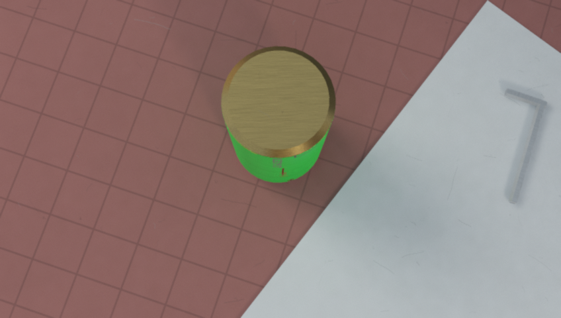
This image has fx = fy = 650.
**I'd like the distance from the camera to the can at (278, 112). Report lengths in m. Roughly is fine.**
0.37

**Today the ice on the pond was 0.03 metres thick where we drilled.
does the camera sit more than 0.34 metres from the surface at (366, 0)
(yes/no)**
Yes

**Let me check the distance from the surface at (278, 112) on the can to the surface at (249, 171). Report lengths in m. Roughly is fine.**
0.12

